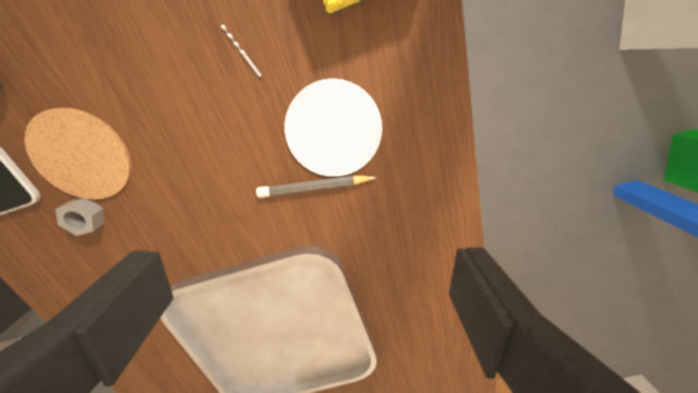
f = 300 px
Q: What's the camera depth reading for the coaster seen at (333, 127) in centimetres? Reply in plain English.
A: Somewhere near 28.5 cm.
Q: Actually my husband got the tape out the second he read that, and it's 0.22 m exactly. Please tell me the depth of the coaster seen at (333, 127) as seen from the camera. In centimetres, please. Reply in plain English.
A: That's given as 22 cm.
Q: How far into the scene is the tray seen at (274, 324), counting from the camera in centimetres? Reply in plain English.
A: Depth: 30.2 cm.
